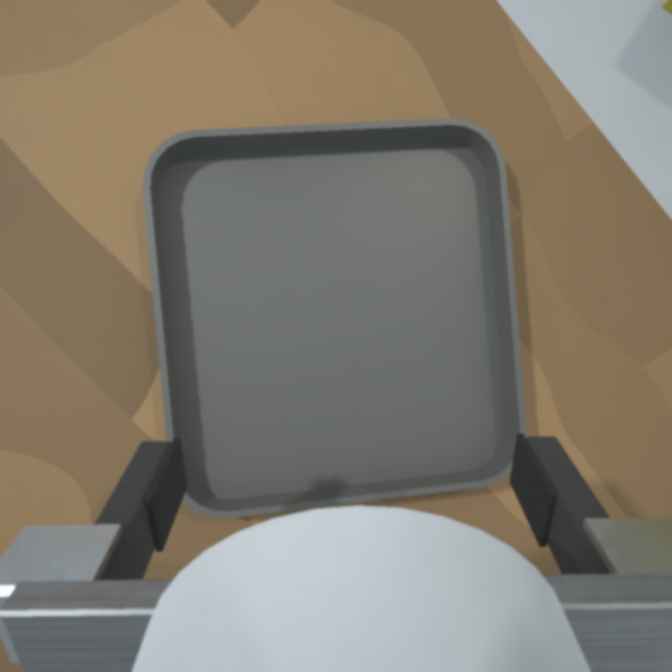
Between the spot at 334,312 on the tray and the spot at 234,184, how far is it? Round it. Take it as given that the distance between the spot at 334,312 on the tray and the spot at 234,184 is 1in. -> 1in
